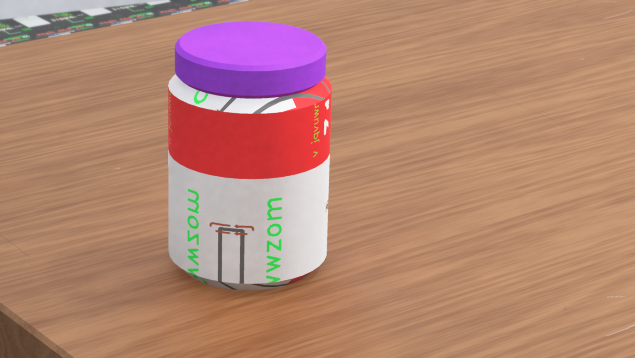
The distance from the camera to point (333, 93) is 109.8 cm.
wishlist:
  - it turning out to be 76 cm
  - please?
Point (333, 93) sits 109.8 cm from the camera.
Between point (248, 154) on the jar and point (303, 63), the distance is 4.6 cm.
